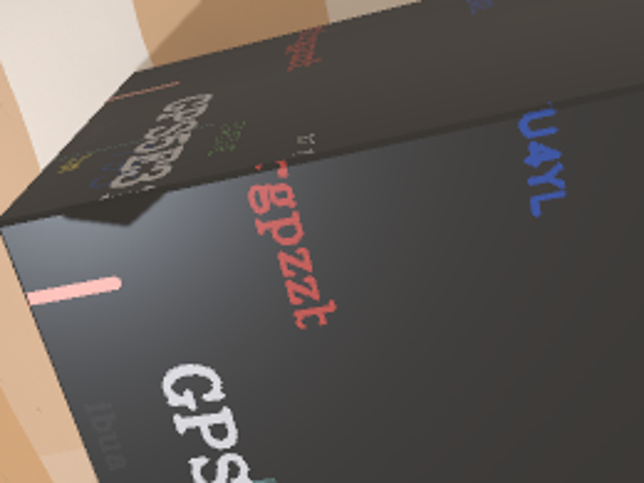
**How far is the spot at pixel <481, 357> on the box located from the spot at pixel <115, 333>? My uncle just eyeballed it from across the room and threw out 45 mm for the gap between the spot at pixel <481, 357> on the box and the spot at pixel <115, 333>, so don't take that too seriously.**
About 51 mm

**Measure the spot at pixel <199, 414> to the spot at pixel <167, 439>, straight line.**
About 7 mm

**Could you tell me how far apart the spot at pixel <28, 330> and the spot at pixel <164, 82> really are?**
About 85 mm

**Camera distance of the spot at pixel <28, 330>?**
About 234 mm

